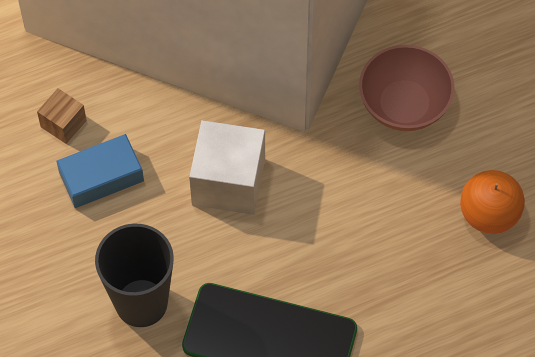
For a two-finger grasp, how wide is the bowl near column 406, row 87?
0.09 metres
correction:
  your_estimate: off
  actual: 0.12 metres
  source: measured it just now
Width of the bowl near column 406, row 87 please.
0.12 metres
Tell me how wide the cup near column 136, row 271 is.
0.09 metres
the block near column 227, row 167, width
0.09 metres
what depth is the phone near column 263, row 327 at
2.26 metres
